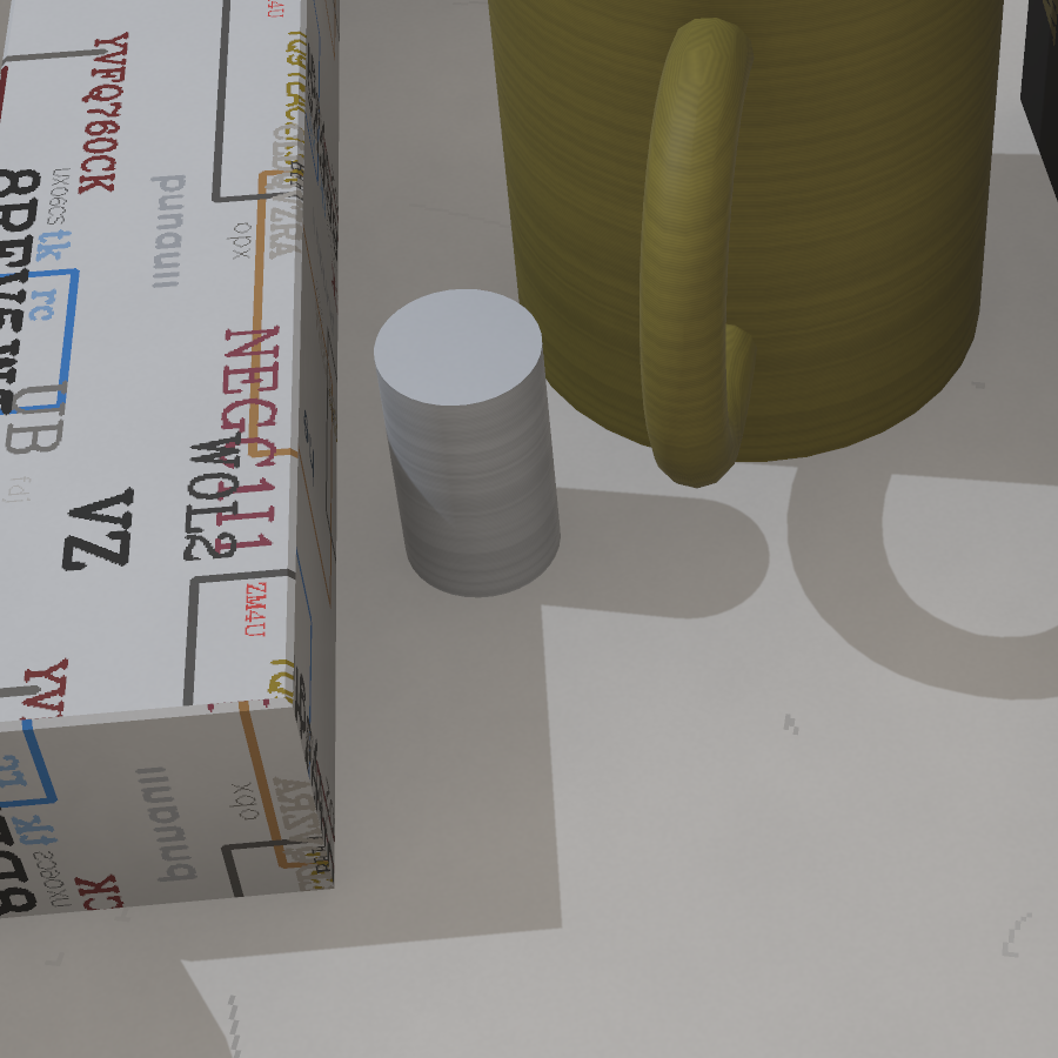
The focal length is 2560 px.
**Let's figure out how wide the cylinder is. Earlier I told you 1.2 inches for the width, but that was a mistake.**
I'd estimate 0.8 inches.

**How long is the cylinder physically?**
close to 1.6 inches

